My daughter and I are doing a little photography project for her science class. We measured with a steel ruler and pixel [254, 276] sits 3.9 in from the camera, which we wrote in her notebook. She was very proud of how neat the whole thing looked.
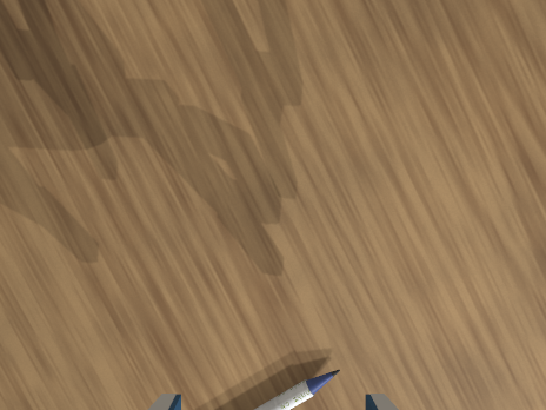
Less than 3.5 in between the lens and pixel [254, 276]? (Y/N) N.
